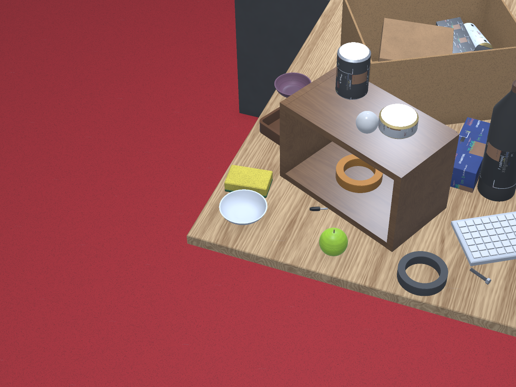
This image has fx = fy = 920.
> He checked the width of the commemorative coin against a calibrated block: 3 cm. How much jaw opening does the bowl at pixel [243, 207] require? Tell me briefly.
Around 11 cm across.
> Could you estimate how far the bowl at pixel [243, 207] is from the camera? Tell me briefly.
Maybe 214 cm.
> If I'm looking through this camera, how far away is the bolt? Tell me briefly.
Roughly 197 cm from the viewpoint.
